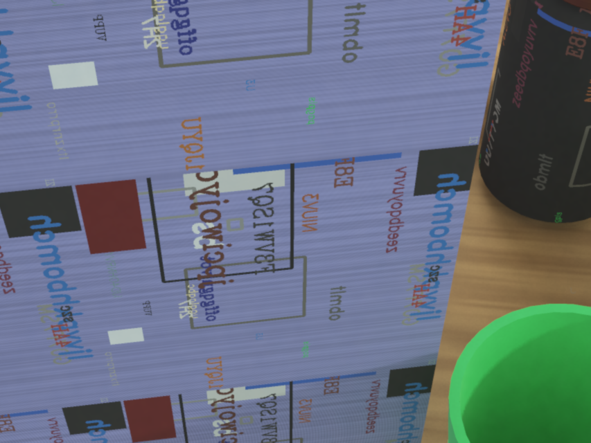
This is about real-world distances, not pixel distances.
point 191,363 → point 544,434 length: 13.1 cm
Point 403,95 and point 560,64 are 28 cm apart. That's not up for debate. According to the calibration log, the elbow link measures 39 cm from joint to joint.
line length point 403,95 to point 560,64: 28 cm
